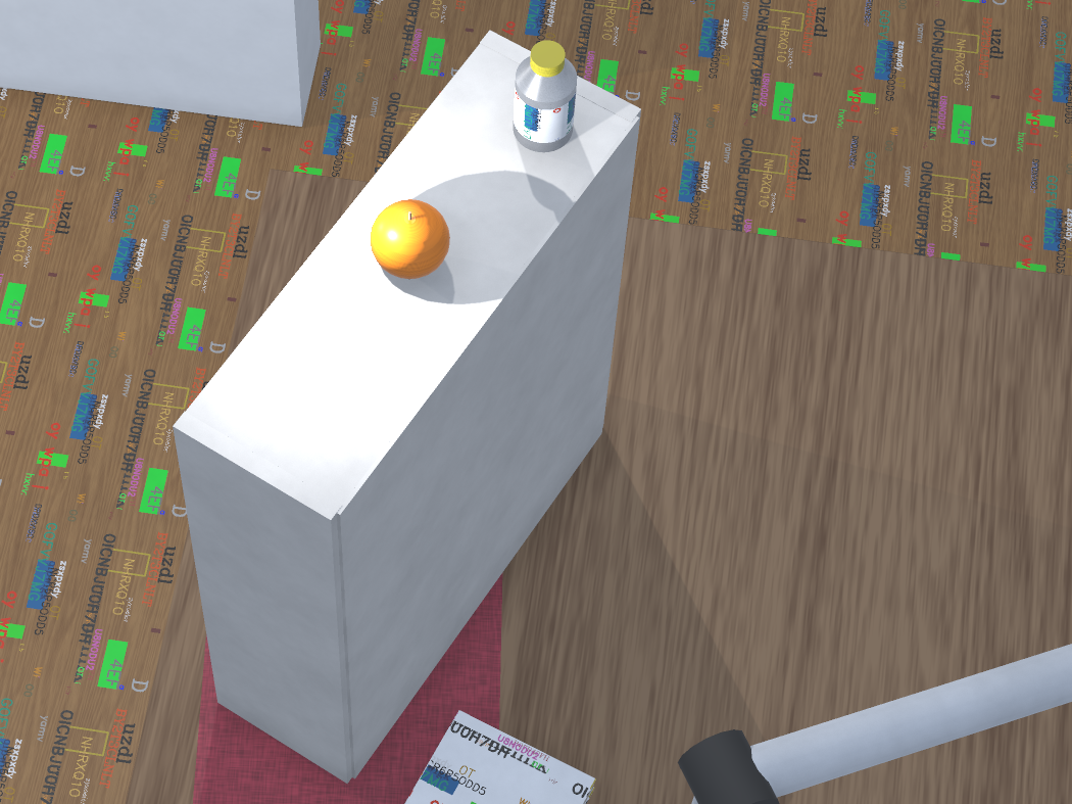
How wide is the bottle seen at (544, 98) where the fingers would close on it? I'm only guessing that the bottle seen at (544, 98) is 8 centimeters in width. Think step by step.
Depth: about 240.8 cm
Edge pixels: (515, 94), (575, 97)
Apparent size = sqrt((575 - 515)^2 + (97 - 94)^2) = 60 px
Focal length: about 2740 px
True size = depth * apparent size / focal length = 240.8 * 60 / 2740 = 5.3 cm
